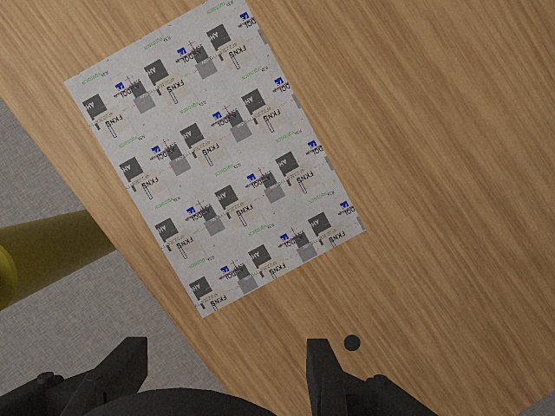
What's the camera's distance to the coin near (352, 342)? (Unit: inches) 17.8 inches
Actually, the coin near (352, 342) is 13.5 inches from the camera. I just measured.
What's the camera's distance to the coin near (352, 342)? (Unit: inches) 13.5 inches
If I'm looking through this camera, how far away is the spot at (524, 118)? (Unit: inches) 12.9 inches
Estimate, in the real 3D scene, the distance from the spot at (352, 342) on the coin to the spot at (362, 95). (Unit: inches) 8.3 inches
